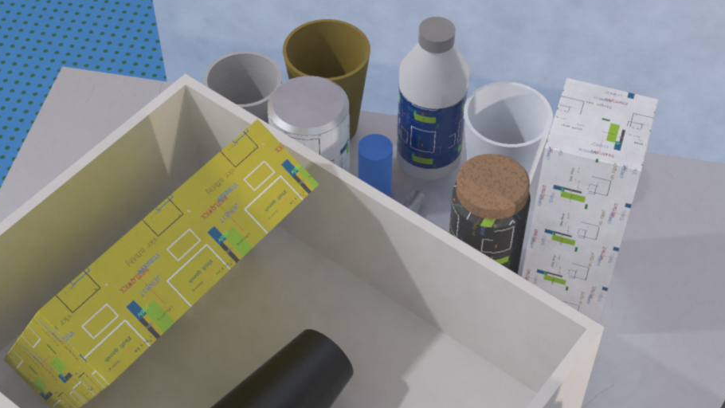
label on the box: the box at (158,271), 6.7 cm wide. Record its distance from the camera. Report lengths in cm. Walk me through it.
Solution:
Physical size = 6.7 cm (as stated)
Endpoints: (126, 234), (192, 304)
Size in the image = √((192 − 126)² + (304 − 234)²) = 96 px
Focal length ≈ 1180 px
Distance = focal length × physical size / size in the image = 1180 × 6.7 / 96 = 82.4 cm
